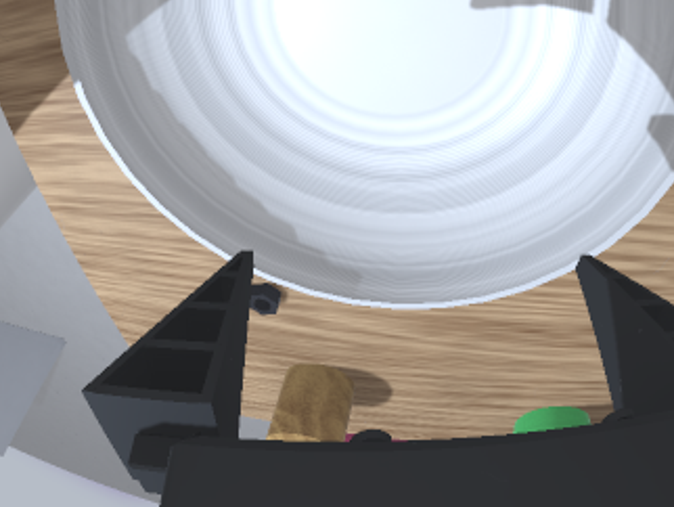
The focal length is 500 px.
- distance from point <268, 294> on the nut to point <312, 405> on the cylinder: 7.9 cm
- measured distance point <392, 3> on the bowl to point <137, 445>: 14.1 cm
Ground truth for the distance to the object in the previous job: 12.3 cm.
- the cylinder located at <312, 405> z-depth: 28.9 cm
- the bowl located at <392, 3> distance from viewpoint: 14.4 cm
